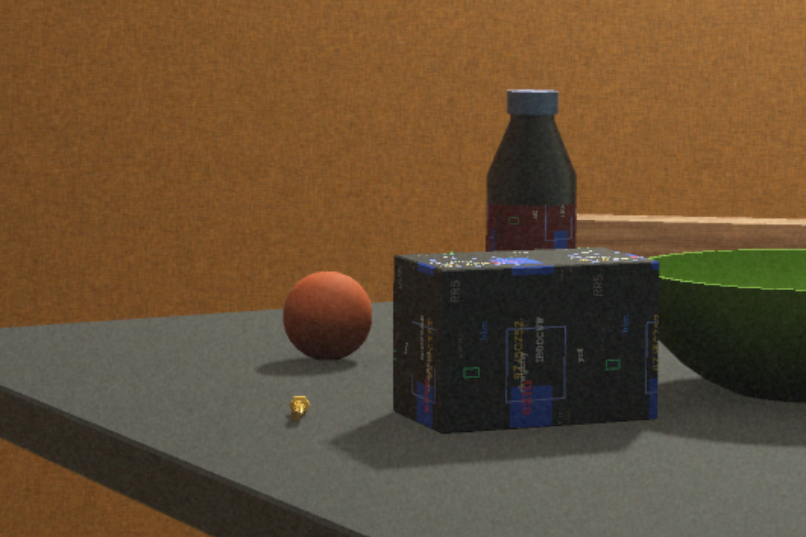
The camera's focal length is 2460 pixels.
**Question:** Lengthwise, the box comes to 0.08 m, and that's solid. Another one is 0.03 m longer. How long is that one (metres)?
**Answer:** 0.11

